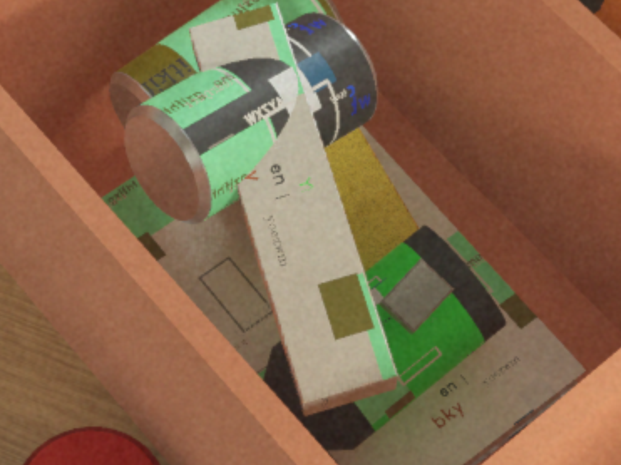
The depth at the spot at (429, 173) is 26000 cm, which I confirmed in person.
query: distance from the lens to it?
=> 26000 cm can't be right. It looks like about 111.4 cm.
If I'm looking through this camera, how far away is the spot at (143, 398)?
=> 98.3 cm
